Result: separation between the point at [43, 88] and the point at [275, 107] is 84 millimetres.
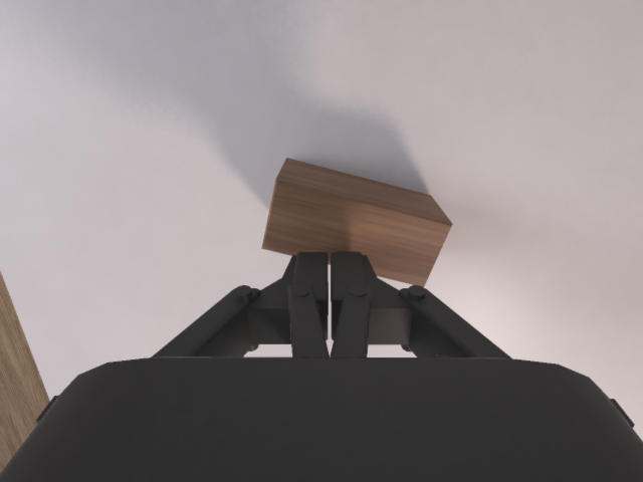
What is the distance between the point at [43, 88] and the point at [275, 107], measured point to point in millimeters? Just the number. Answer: 84
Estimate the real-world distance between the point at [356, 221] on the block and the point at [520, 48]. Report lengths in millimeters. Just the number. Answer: 80
